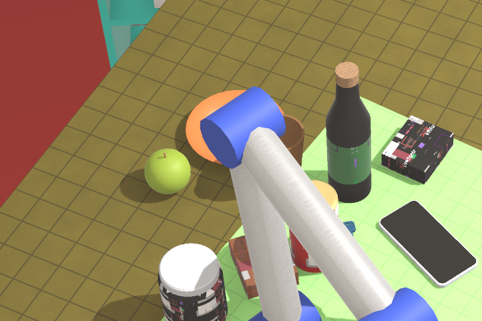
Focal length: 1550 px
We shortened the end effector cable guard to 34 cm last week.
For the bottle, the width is 6 cm.
